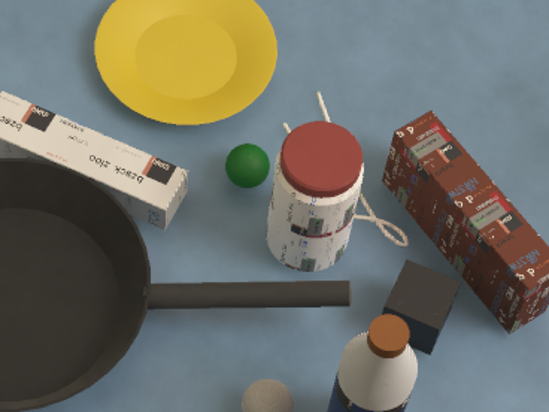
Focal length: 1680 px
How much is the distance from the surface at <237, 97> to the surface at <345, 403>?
0.36 meters

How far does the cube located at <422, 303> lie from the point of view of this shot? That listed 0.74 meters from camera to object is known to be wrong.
1.41 meters

